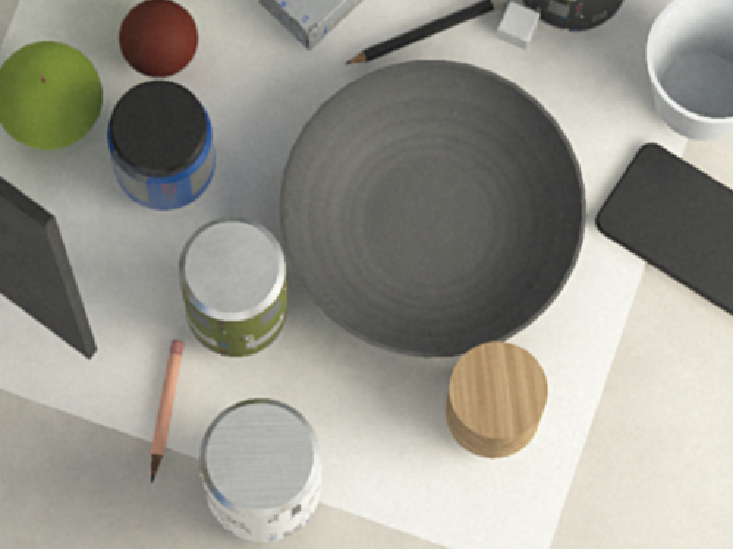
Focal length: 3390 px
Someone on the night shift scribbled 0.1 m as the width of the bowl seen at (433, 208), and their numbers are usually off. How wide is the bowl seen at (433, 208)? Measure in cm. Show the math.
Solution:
Depth ≈ 218.3 cm
Edges: (280, 208), (585, 208)
Span in the image = 585 − 280 = 305 px
True span = depth × span in the image / focal length = 218.3 × 305 / 3390 = 19.6 cm
